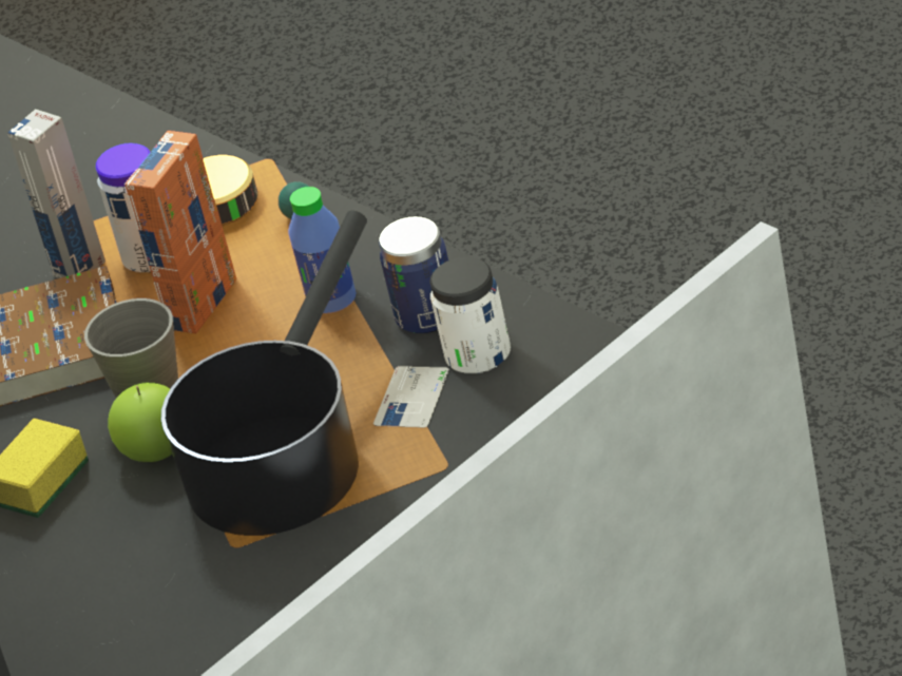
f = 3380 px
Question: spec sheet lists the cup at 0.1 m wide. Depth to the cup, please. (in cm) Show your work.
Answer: Actual span ~ 10.0 cm (as stated)
Endpoints: (91, 354), (175, 339)
Apparent span = sqrt((175 - 91)**2 + (354 - 339)**2) = 85 px
Distance = focal length * actual span / apparent span = 3380 * 10.0 / 85 = 397.6 cm
